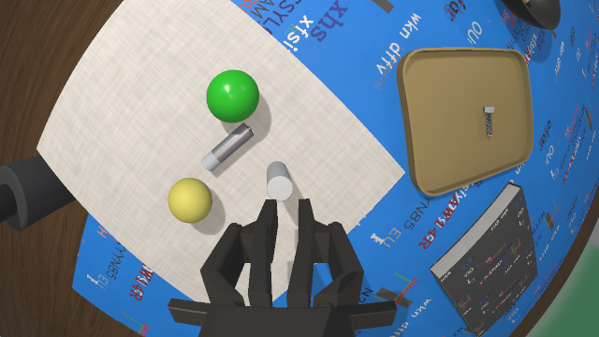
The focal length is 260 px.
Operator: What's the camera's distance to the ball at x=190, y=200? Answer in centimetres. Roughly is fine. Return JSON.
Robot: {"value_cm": 19}
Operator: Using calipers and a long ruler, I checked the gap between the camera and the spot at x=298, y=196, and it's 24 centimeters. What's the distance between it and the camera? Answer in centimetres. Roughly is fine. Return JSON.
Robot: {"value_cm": 24}
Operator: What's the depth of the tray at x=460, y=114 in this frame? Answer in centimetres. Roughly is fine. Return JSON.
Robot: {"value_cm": 24}
